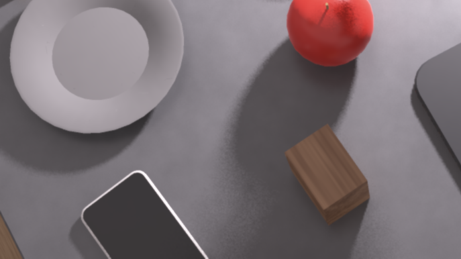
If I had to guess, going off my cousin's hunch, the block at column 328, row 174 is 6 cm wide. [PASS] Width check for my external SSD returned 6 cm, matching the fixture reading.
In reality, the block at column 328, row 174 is 5 cm wide.
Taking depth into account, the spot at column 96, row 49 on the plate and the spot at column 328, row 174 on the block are 27 cm apart.
